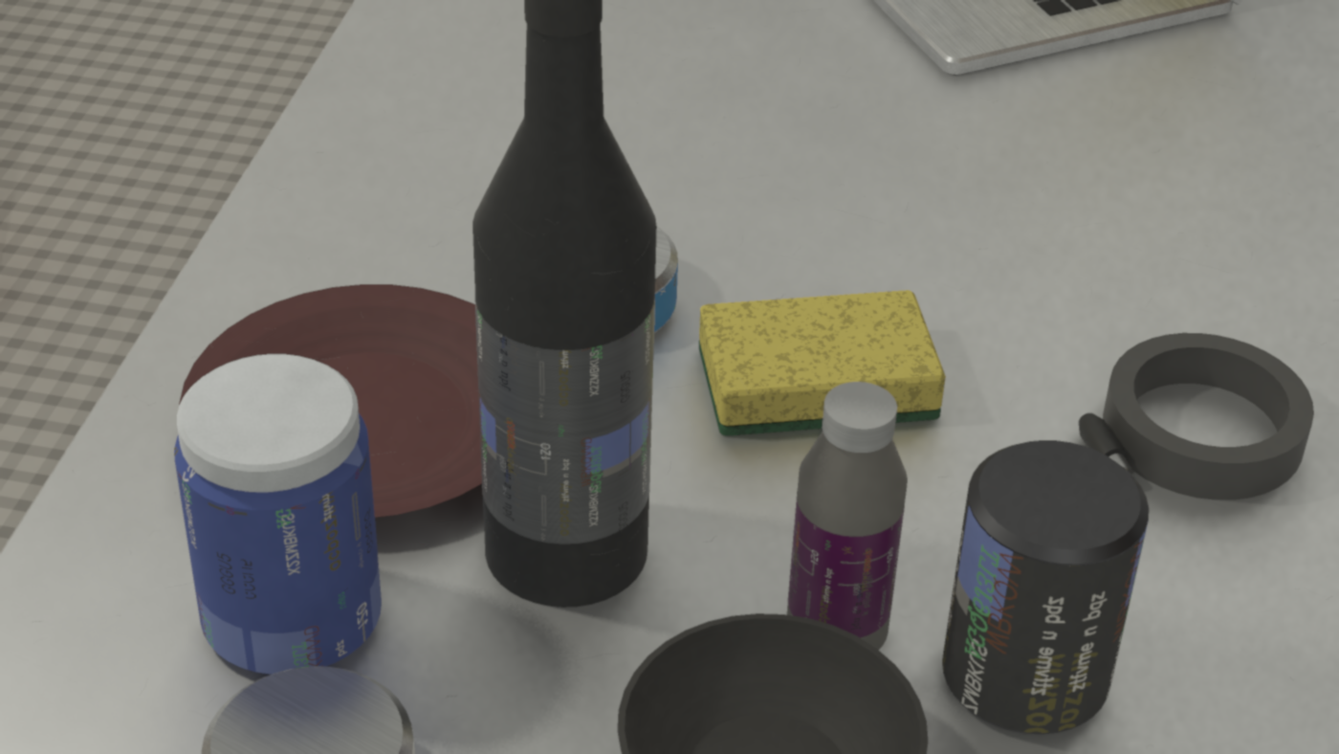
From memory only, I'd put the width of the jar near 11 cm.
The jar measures 8 cm across.
